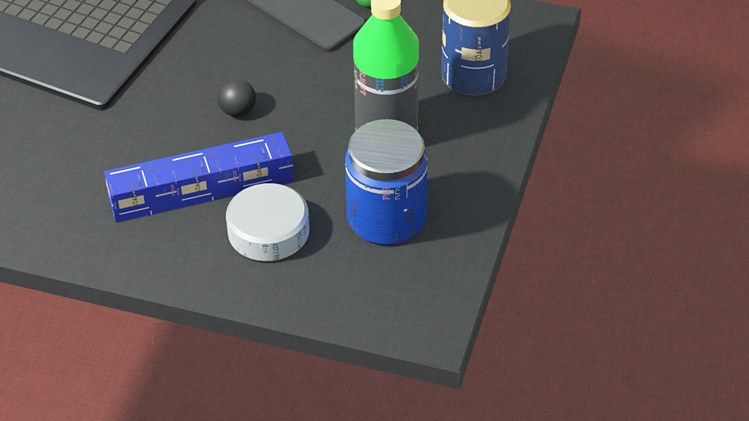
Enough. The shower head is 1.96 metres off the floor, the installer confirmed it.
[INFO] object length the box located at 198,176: 0.2 metres
